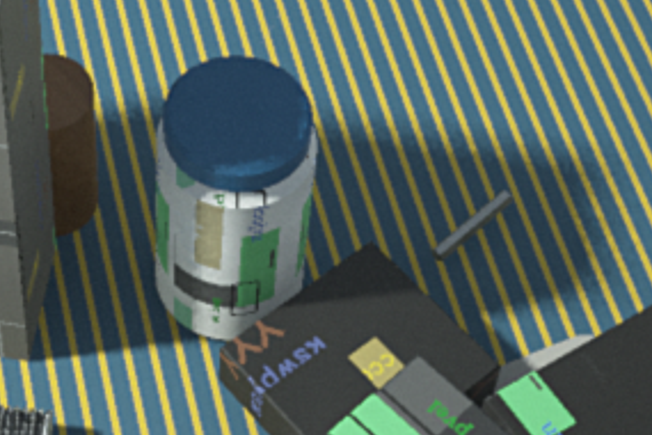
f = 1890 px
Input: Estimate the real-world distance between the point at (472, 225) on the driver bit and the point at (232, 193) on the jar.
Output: Straight line: 15.9 cm.
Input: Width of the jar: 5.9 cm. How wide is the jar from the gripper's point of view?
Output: 5.9 cm wide.
